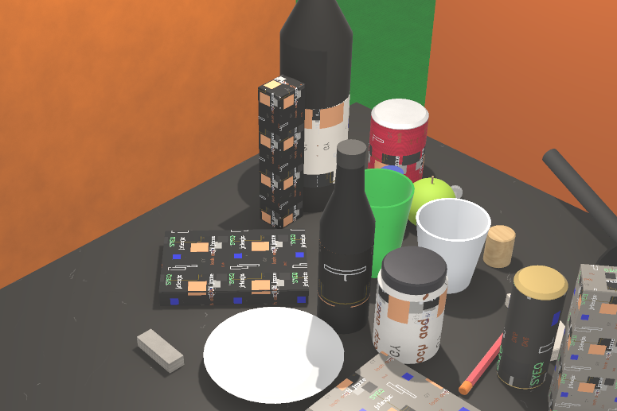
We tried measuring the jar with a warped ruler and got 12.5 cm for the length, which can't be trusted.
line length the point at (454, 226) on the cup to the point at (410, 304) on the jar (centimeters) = 20.7
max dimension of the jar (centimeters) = 12.9
